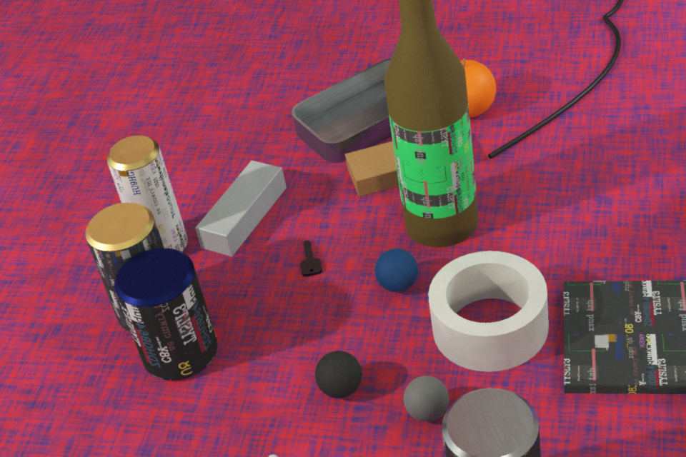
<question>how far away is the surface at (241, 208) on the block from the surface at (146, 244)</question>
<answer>16.5 centimetres</answer>
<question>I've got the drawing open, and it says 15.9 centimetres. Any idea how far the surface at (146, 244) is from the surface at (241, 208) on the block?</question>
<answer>15.9 centimetres</answer>
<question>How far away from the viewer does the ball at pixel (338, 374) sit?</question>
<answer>105 centimetres</answer>
